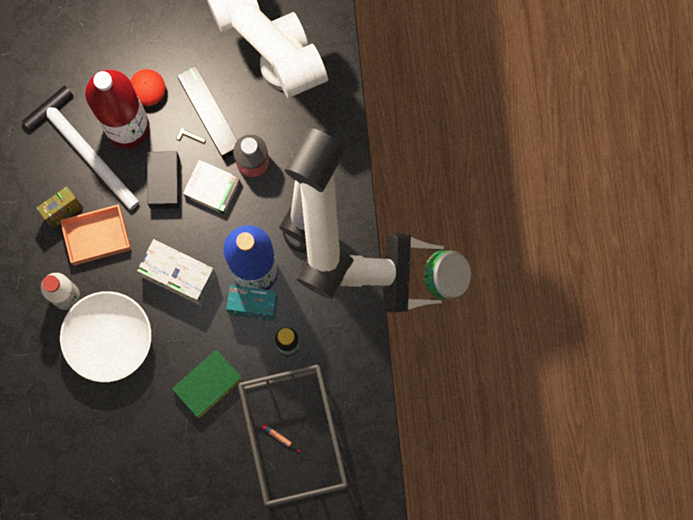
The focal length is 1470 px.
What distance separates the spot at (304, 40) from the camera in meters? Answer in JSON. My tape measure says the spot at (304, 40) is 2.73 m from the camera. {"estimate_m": 2.73}
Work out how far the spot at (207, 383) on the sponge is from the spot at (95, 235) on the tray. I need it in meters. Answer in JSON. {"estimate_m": 0.37}
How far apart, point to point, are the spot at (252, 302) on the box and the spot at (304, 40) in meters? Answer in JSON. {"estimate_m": 0.5}
